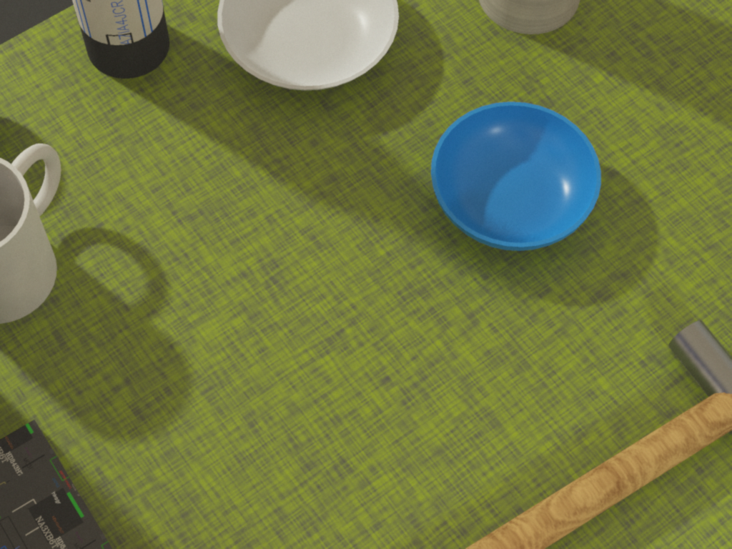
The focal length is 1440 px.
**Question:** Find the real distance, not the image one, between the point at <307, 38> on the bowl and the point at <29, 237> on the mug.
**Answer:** 27 cm

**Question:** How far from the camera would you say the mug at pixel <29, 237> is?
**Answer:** 88.6 cm

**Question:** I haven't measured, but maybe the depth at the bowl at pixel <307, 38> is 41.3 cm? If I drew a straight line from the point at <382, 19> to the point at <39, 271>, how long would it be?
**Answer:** 30.7 cm

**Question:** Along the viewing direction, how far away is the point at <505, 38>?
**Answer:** 104.6 cm

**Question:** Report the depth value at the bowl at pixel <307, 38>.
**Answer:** 104 cm

